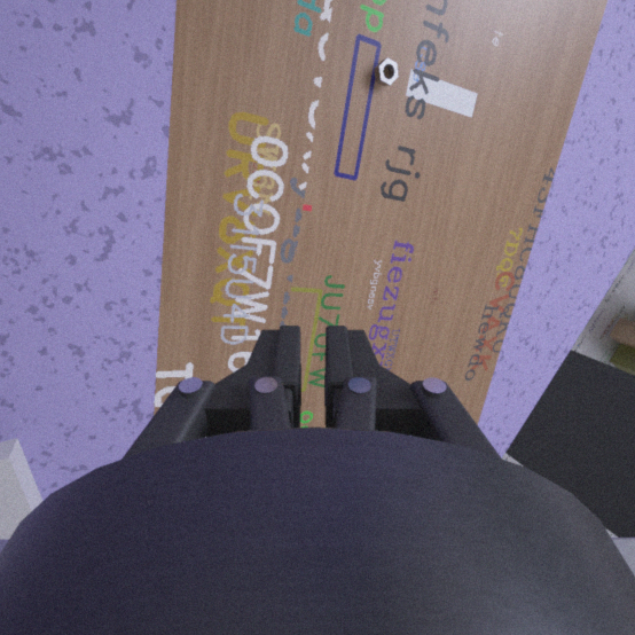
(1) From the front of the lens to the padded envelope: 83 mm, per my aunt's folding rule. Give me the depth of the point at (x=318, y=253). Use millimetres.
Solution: The range from the camera to the point at (x=318, y=253) is 278 mm.
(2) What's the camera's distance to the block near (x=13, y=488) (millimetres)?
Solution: The camera is separated from the block near (x=13, y=488) by 227 mm.
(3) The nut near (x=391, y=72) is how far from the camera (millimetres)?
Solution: The nut near (x=391, y=72) has a depth from the camera of 256 mm.
